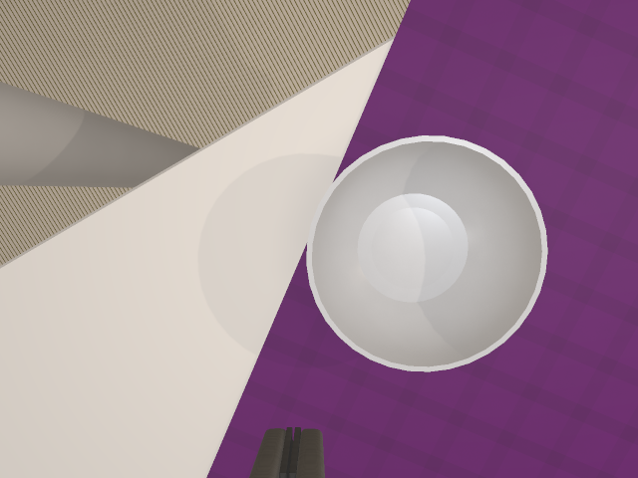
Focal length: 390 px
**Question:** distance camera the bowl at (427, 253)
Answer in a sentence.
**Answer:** The z-distance from the camera to the bowl at (427, 253) is 247 mm.

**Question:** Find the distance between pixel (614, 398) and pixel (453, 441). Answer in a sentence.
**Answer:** The vector from pixel (614, 398) to pixel (453, 441) has a length of 109 mm.

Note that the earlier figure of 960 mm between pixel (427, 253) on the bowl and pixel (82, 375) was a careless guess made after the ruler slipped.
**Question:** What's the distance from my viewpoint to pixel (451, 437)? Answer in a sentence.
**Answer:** The depth of pixel (451, 437) is 265 mm.

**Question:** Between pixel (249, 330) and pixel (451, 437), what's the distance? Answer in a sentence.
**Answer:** Measured point to point, pixel (249, 330) and pixel (451, 437) are 154 mm apart.

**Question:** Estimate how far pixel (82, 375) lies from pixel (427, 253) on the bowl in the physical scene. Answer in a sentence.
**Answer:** The straight-line distance between pixel (427, 253) on the bowl and pixel (82, 375) is 245 mm.

